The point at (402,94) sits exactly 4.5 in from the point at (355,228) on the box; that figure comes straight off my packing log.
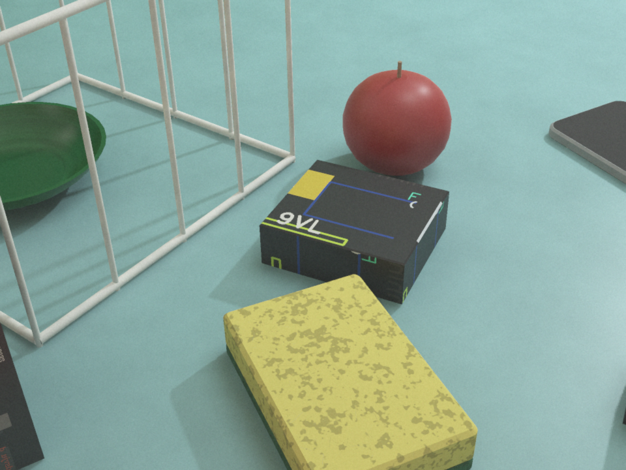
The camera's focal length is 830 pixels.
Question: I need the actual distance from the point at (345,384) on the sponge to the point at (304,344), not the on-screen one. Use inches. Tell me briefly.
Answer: Straight line: 1.4 in.

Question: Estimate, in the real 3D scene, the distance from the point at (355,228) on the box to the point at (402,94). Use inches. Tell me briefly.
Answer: 4.5 in

